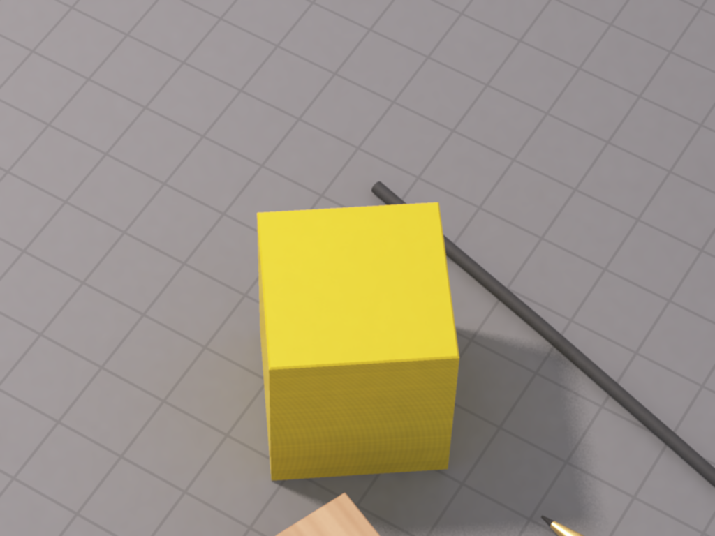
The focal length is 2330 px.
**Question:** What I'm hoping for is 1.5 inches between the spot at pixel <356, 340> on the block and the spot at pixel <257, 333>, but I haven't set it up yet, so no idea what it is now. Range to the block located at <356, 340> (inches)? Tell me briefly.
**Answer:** Looks like 27 inches.

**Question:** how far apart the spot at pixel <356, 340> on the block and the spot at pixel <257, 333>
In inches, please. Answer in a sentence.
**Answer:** It comes to 3.4 inches.

